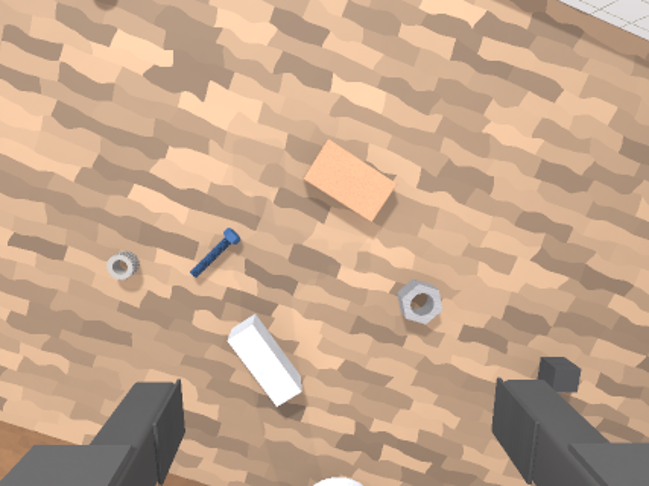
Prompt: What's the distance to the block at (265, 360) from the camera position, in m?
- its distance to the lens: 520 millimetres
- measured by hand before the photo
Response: 0.52 m.

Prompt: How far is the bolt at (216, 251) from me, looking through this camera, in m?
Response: About 0.511 m.

